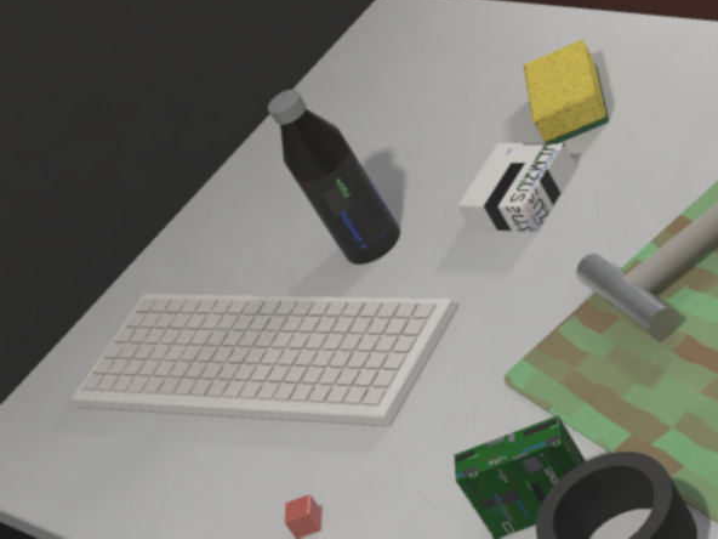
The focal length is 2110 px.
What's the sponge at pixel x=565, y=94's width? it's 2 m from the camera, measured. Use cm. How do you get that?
Distance from the camera ≈ 200.0 cm (from the question)
Edge pixels: (530, 108), (599, 79)
Span in the image = √((599 − 530)² + (108 − 79)²) = 75 px
Real span = distance from the camera × span in the image / focal length = 200.0 × 75 / 2110 = 7.1 cm
